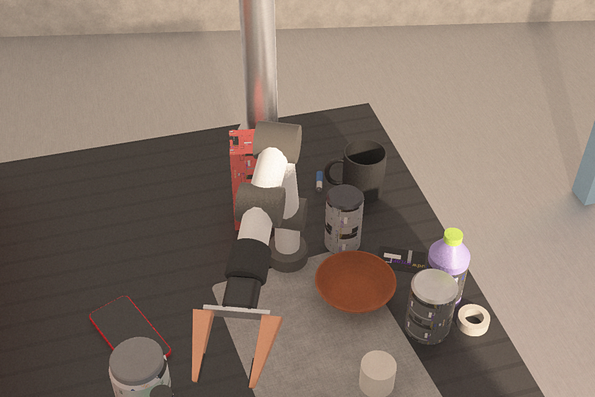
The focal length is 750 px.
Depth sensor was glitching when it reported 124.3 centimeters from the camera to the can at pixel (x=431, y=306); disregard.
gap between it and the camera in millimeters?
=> About 1166 mm.
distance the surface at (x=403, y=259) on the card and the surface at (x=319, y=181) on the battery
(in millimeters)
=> About 249 mm.
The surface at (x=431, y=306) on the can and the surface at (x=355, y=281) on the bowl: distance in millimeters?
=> About 194 mm.
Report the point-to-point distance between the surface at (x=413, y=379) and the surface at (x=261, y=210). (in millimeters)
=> About 381 mm.
